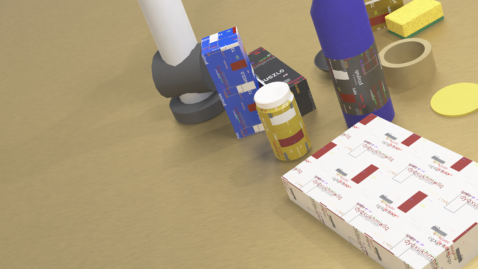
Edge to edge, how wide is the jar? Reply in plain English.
I'd put it at 2.6 in.
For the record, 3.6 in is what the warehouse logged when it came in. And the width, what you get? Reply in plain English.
It's 3.6 in, as stated.
